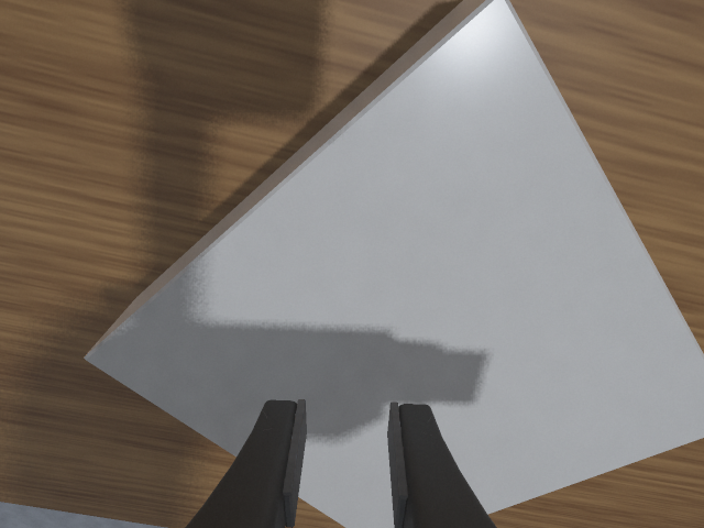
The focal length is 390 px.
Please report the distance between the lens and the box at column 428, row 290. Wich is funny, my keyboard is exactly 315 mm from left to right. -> Roughly 94 mm.
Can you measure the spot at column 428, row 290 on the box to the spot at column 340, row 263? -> Roughly 22 mm.
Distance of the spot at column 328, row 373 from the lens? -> Roughly 110 mm.
